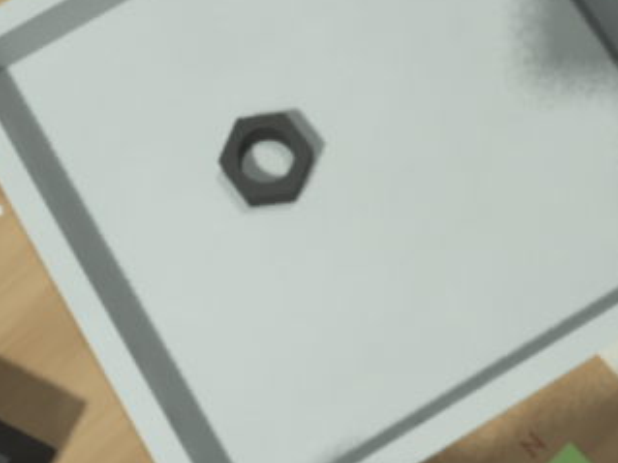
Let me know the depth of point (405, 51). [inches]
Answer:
Around 6.8 inches
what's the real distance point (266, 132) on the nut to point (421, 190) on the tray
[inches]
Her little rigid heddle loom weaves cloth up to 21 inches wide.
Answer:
Around 1.3 inches
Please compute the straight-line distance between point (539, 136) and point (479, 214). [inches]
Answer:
Around 0.8 inches
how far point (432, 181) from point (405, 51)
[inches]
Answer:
Around 1.1 inches
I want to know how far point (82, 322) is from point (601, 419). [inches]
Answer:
Around 4 inches
